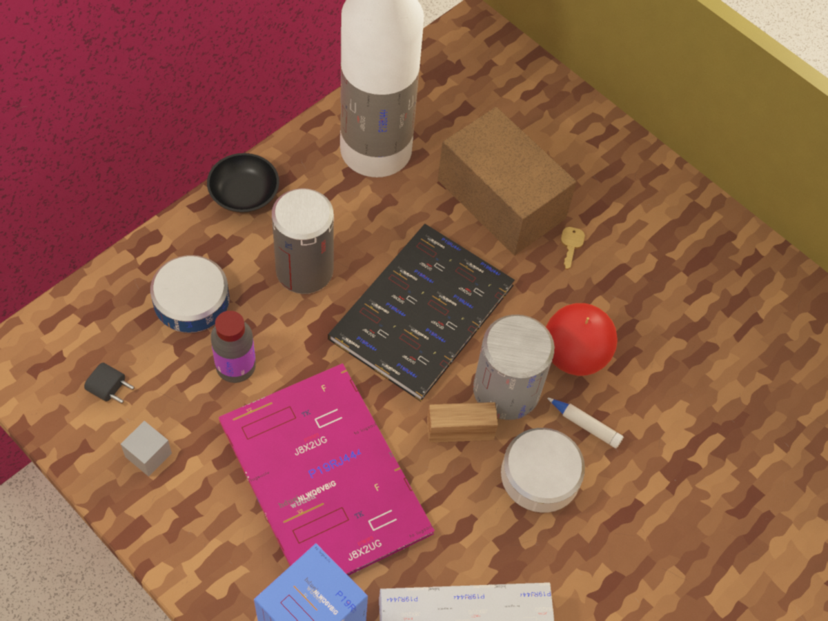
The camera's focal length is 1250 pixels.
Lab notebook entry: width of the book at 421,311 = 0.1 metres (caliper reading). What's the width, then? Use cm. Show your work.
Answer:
Physical size ≈ 10.0 cm, as given
So the width is 10.0 cm.
